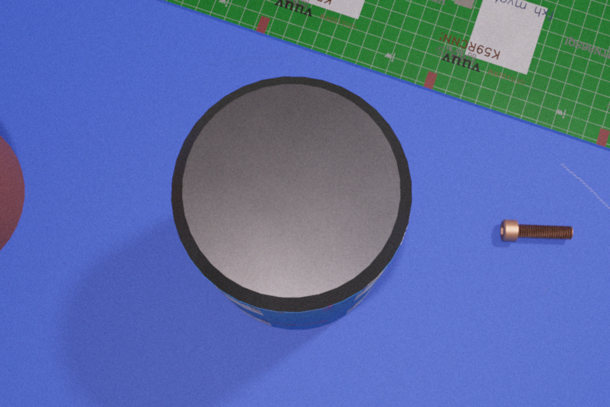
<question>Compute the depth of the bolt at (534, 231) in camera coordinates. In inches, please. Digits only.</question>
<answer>14</answer>
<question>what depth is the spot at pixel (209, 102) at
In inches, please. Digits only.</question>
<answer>14.8</answer>
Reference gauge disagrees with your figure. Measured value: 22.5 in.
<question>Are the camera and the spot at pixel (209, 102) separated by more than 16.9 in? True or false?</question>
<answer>true</answer>
